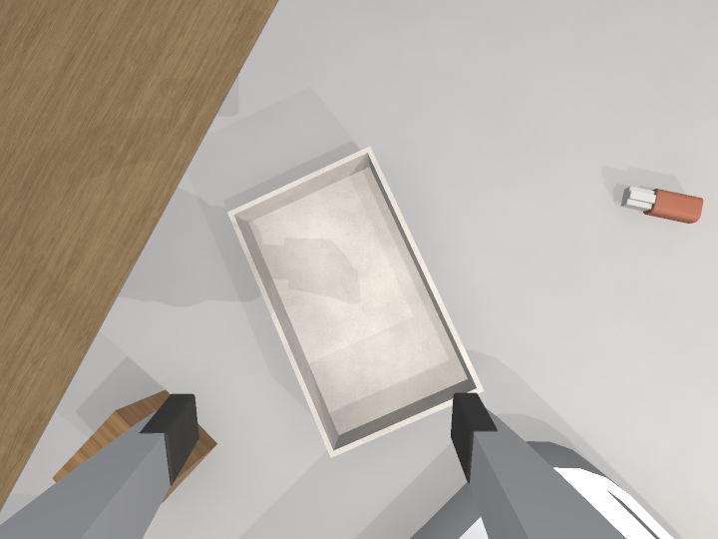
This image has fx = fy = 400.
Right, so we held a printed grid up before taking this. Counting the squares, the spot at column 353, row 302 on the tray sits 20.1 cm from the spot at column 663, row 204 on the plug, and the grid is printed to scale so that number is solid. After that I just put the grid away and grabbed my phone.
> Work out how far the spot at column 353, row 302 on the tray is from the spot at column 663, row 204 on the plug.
20.1 cm
